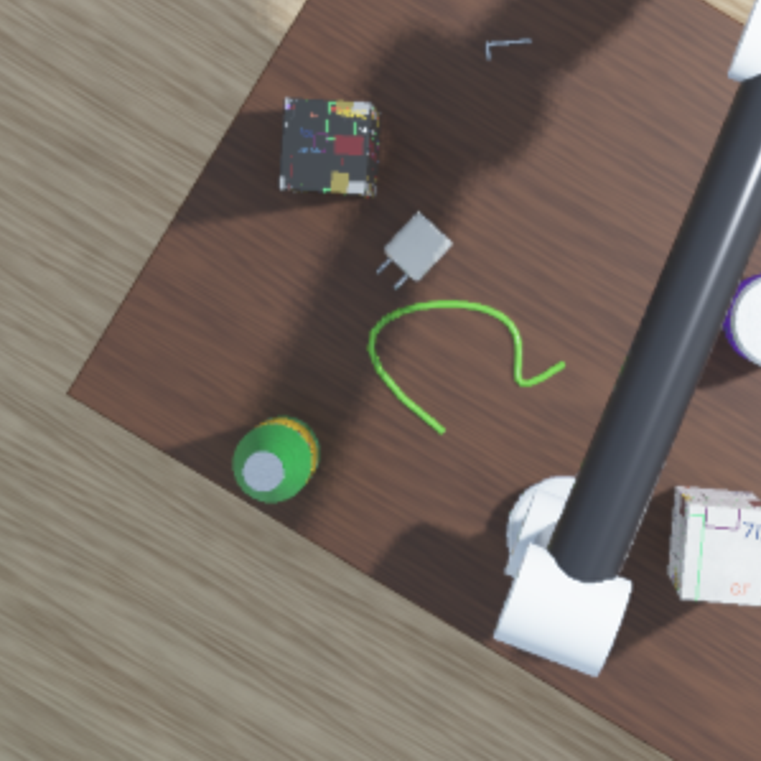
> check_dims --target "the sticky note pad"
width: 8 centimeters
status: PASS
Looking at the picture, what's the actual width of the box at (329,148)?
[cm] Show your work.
Depth ≈ 265.4 cm
Opposite edges: (284, 144), (378, 150)
Span in the image = √((378 - 284)² + (150 - 144)²) = 94 px
Focal length ≈ 3520 px
Actual span = depth · span in the image / focal length = 265.4 · 94 / 3520 = 7.1 cm
